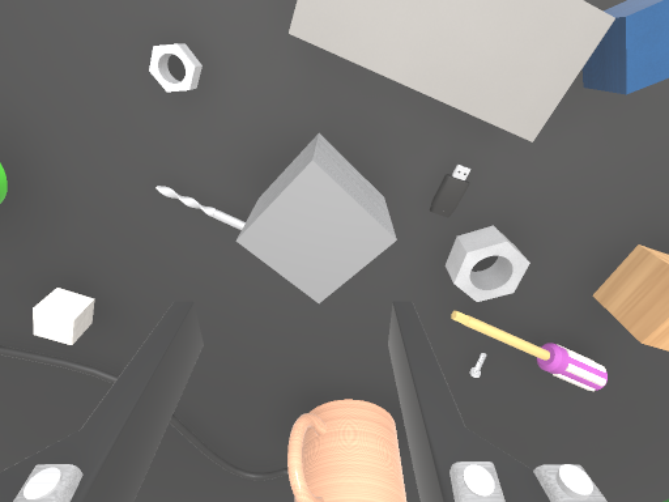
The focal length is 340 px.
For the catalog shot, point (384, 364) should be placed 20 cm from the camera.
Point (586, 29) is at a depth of 13.4 cm.
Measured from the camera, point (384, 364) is 27.5 cm away.
